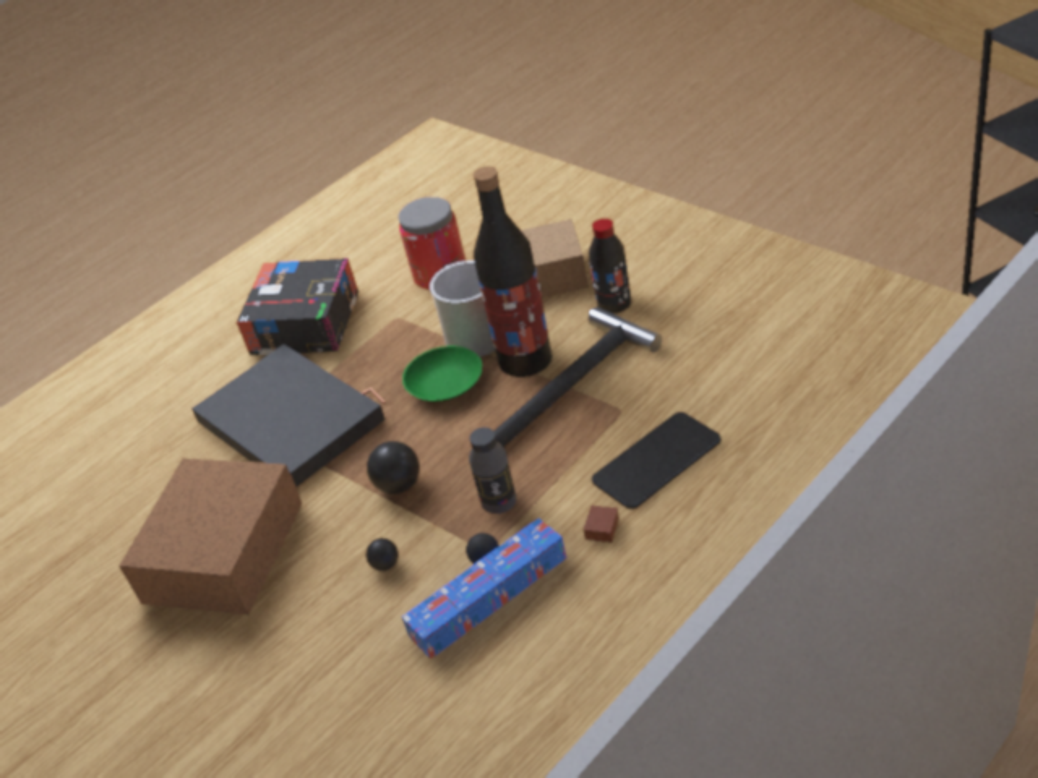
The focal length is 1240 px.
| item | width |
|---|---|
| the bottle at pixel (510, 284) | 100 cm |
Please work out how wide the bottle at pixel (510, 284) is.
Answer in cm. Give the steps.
100 cm can't be right, so I'll go by the picture.
Distance ≈ 157.7 cm
Edges: (478, 277), (534, 266)
Apparent size = √((534 − 478)² + (277 − 266)²) = 57 px
Physical size = distance × apparent size / focal length = 157.7 × 57 / 1240 = 7.2 cm
